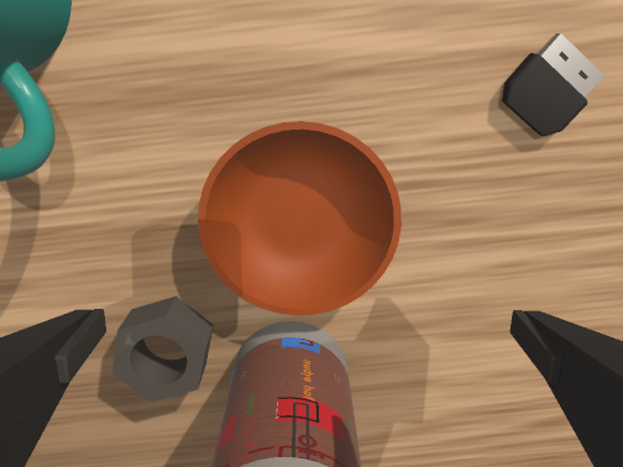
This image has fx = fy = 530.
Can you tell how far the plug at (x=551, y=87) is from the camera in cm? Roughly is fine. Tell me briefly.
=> About 21 cm.
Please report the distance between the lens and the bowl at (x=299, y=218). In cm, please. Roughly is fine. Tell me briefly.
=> Approximately 23 cm.
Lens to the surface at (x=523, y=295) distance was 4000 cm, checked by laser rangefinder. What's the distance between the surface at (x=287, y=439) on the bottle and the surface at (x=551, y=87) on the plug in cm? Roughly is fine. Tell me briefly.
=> It comes to 17 cm.
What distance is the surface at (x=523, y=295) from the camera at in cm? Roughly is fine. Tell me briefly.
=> I think there's been a mix-up: it looks like 25 cm, not 4000 cm.
